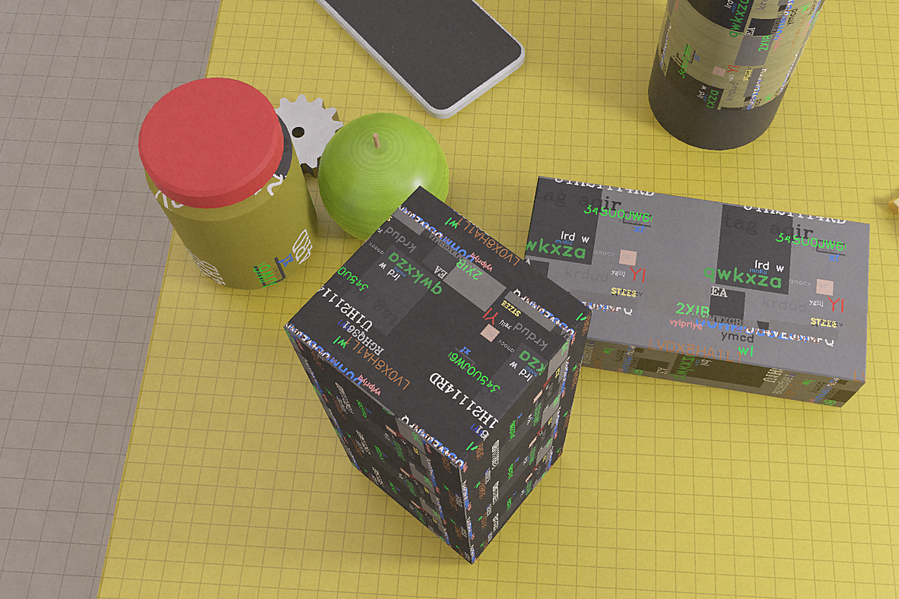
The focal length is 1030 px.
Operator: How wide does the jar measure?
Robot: Somewhere near 6.9 cm.
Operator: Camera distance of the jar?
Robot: It's about 46.8 cm away.
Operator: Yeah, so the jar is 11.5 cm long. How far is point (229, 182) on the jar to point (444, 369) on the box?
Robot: I get 17.8 cm.
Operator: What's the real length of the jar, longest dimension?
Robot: I'll go with the given 11.5 cm.
